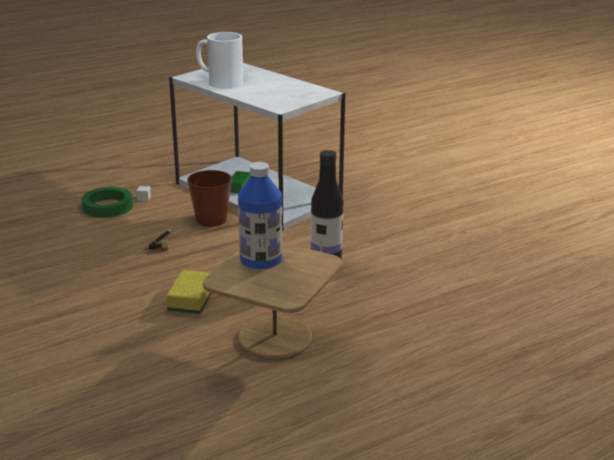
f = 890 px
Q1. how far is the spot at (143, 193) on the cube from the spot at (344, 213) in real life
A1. approx. 1.4 ft

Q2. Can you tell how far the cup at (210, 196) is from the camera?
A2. approx. 5.9 ft

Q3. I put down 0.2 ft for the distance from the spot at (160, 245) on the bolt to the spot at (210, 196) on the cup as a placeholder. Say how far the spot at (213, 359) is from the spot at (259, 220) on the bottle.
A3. approx. 0.8 ft

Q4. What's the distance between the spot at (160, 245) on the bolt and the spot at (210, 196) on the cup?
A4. approx. 0.5 ft

